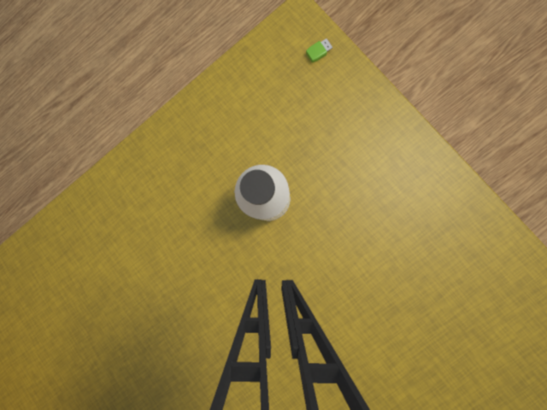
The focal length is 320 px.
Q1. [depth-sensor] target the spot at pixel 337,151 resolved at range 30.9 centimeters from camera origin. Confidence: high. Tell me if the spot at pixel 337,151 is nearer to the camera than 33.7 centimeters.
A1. Yes.

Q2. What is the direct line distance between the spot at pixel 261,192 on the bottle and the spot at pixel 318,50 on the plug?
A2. 17.9 centimeters.

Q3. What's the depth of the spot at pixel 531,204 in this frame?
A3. 91.5 centimeters.

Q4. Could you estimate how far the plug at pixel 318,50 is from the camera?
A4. 31 centimeters.

